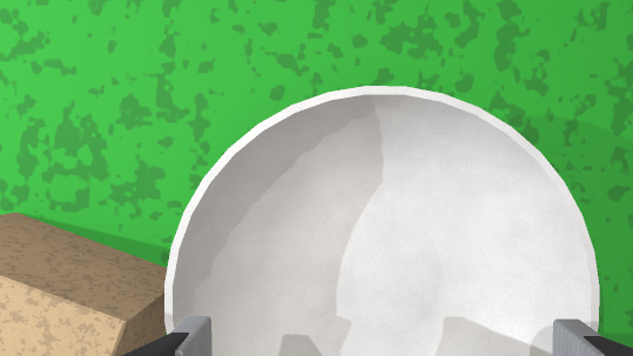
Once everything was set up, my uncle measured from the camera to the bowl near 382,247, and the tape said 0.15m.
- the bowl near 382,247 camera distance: 0.15m
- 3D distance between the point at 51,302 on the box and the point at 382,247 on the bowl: 0.1m
